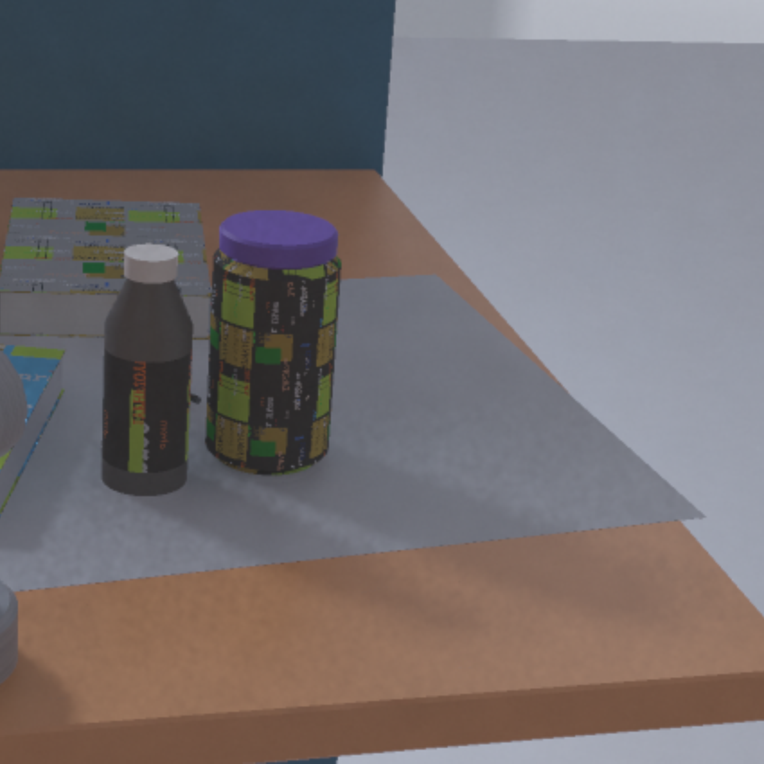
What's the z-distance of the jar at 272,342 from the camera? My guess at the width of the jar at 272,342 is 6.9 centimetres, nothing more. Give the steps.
Physical span ≈ 7.3 cm
Edge pixels: (211, 340), (335, 345)
Apparent span = √((335 − 211)² + (345 − 340)²) = 124 px
Focal length ≈ 1840 px
Distance = focal length × physical span ÷ apparent span = 1840 × 7.3 ÷ 124 = 108.3 cm
